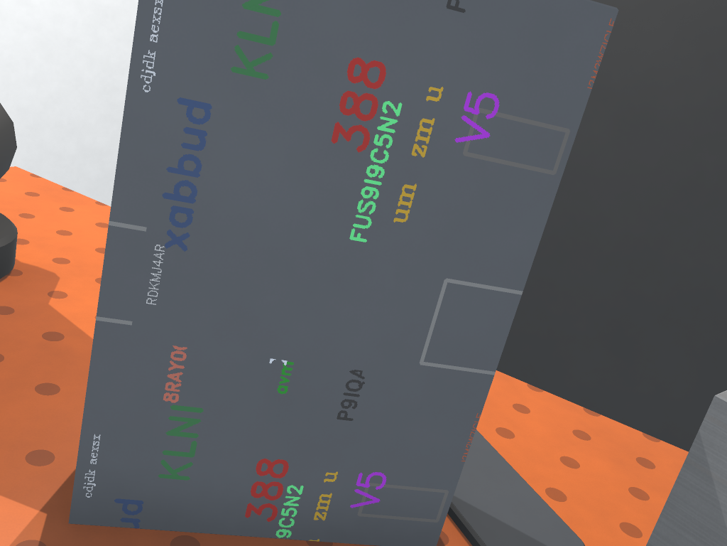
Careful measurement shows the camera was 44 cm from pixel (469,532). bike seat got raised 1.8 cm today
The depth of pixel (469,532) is 44 cm.
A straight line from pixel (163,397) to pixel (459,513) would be 20 cm long.
